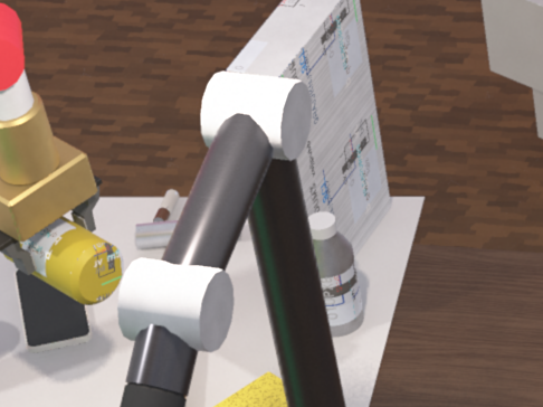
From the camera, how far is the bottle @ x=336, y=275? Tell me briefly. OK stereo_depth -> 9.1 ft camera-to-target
It's 9.1 ft away.
